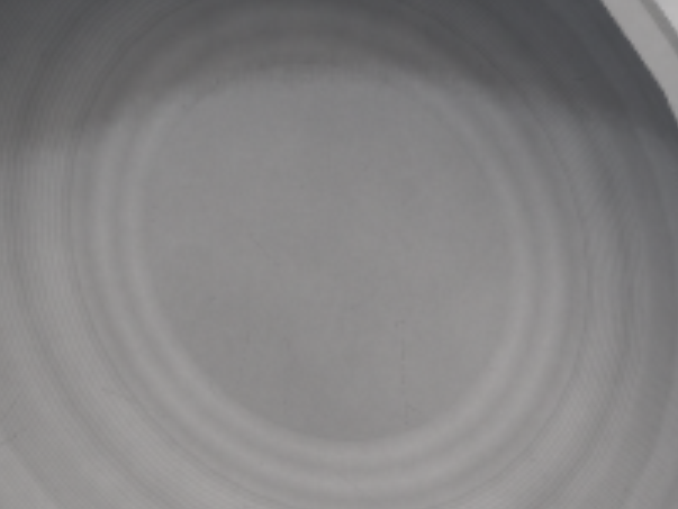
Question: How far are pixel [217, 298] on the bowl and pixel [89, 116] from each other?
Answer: Roughly 0.032 m.

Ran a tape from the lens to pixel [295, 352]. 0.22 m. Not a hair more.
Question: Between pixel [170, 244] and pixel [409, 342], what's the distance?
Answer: It comes to 0.038 m.

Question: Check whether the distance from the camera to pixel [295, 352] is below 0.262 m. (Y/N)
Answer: Y

